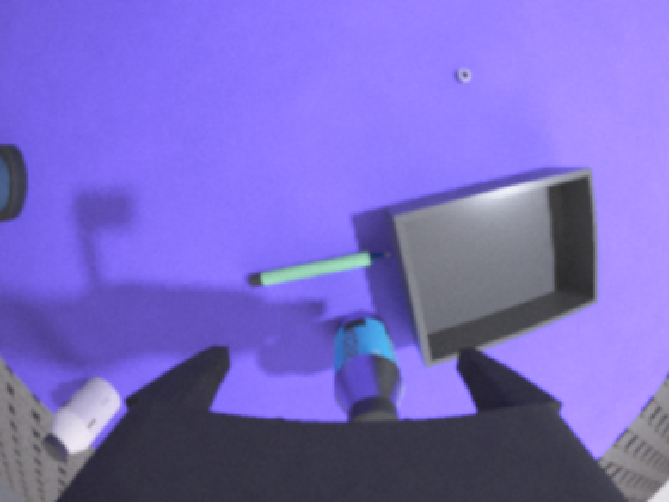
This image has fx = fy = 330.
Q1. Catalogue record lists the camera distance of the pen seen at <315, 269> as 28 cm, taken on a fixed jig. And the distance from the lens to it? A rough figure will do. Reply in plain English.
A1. You said it's 28 cm.

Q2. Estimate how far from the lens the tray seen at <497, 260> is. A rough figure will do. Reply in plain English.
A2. Depth: 29 cm.

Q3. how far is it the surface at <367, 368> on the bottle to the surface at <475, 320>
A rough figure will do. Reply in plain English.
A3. 15 cm

